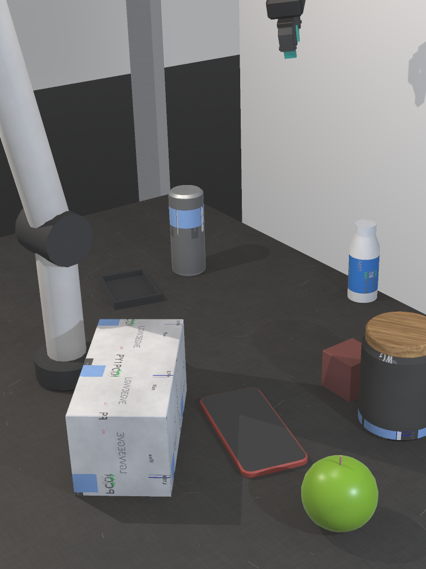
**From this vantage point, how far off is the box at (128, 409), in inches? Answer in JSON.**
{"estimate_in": 35.7}

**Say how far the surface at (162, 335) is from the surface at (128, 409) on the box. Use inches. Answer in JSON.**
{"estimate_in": 6}

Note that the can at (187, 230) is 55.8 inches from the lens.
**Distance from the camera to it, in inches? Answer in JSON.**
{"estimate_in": 55.8}

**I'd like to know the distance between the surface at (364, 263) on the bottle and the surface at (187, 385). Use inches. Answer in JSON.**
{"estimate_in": 13.5}

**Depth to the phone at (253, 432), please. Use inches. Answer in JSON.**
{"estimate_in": 41.5}

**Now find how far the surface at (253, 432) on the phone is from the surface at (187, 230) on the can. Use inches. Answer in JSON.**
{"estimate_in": 17.9}

